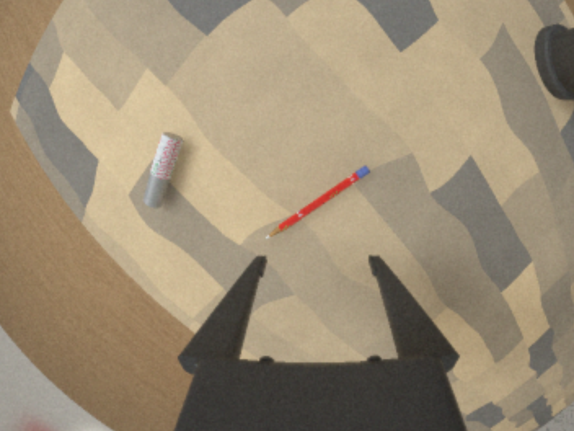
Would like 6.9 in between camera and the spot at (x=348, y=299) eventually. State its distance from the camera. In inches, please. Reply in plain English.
Close to 11.1 in.

